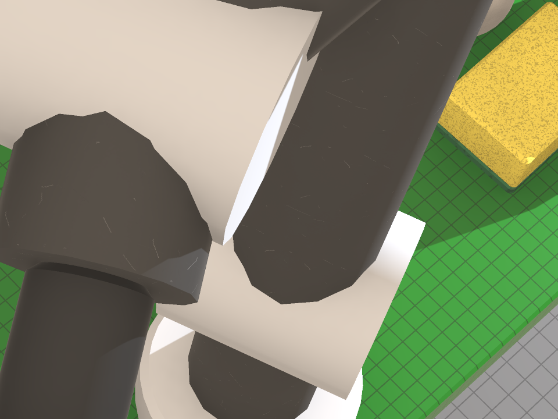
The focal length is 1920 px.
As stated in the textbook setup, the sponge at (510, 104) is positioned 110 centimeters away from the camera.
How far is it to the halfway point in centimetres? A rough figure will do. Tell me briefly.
Going by the figure you gave, it's 55 centimeters.
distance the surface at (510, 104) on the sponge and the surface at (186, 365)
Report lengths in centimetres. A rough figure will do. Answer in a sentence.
The vector from the surface at (510, 104) on the sponge to the surface at (186, 365) has a length of 25 centimeters.
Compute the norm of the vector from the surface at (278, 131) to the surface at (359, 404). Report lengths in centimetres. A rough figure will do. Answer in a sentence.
Going straight from the surface at (278, 131) to the surface at (359, 404) covers 39 centimeters.
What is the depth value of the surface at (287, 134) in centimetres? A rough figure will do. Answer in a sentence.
The surface at (287, 134) has a depth from the camera of 75 centimeters.
